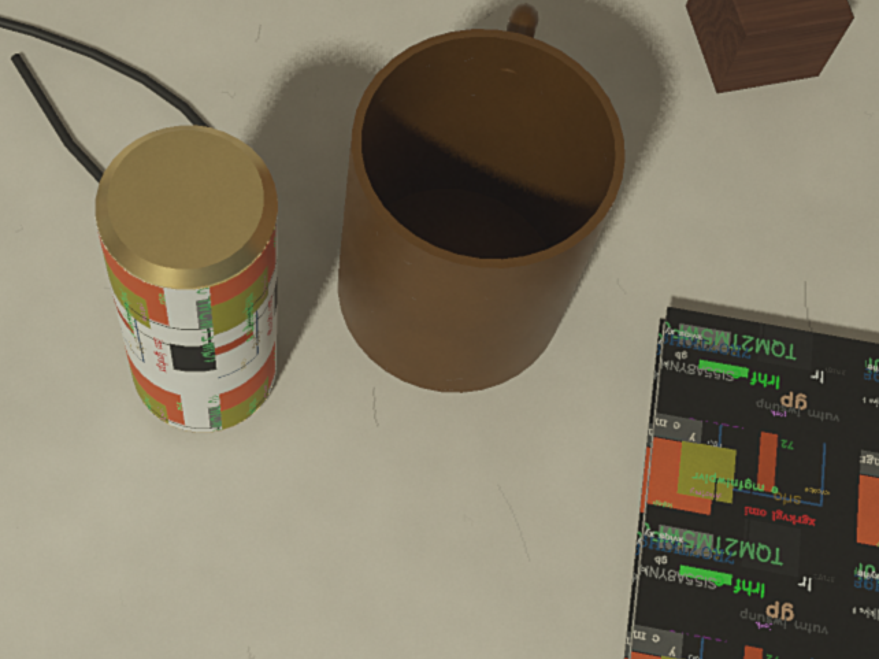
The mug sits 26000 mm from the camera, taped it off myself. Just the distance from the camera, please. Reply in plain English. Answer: It looks closer to 581 mm, so I'd double-check that 26000 mm.
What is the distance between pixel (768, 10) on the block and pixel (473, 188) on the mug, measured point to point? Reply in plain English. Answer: The distance is about 128 mm.
